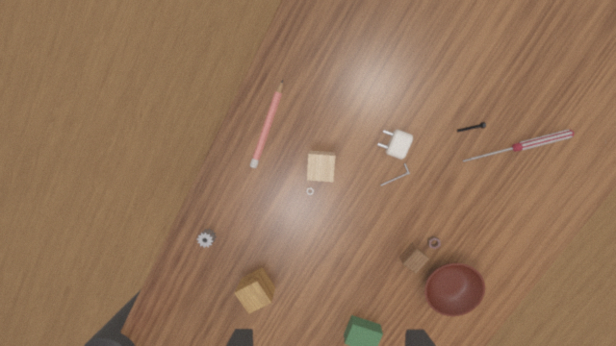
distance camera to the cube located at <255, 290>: 17.2 inches
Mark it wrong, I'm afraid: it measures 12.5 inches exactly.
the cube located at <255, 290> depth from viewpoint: 12.5 inches
